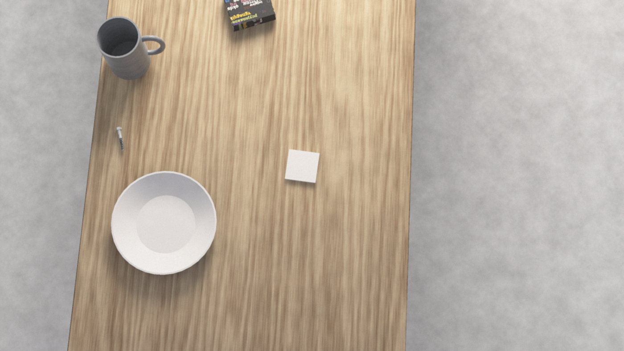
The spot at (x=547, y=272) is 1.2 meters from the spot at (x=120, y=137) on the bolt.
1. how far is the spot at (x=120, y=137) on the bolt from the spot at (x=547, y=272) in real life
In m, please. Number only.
1.2
